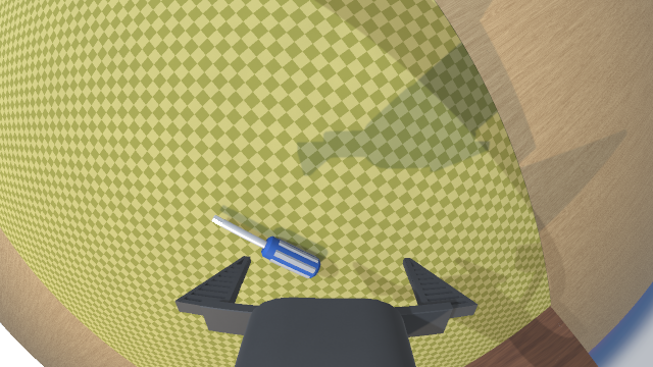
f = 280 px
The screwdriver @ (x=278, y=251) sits 9.8in from the camera.
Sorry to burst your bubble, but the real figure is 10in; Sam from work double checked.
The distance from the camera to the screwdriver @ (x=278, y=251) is 10in.
